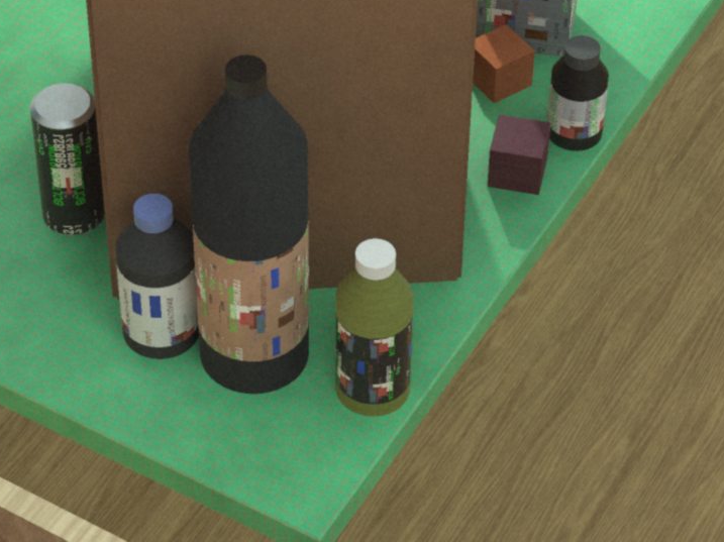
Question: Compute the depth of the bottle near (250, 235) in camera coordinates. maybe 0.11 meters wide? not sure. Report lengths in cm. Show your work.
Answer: True size: about 8.5 cm
Opposite edges: (193, 224), (307, 223)
Size in pixels = sqrt((307 - 193)^2 + (224 - 223)^2) = 114 px
Focal length: about 2470 px
Distance from the camera = focal length * true size / size in pixels = 2470 * 8.5 / 114 = 184.2 cm
